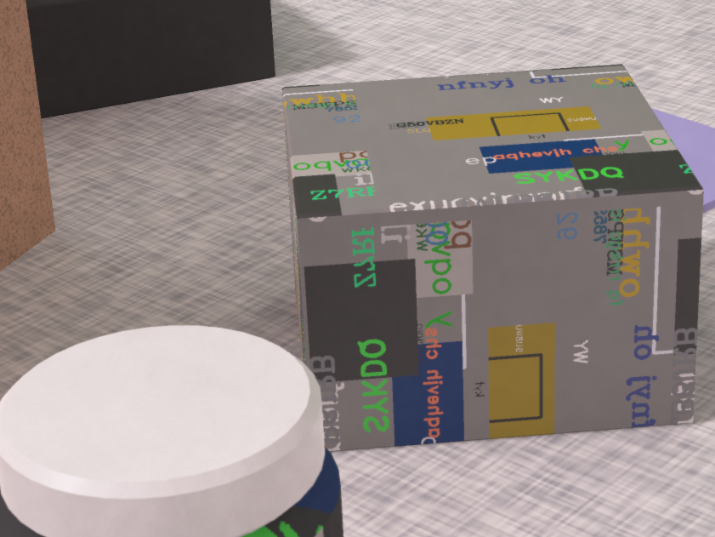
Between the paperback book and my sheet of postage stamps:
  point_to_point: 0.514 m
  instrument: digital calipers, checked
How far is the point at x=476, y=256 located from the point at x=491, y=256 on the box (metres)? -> 0.004
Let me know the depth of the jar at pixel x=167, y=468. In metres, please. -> 0.294
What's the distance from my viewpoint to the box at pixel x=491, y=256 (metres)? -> 0.473
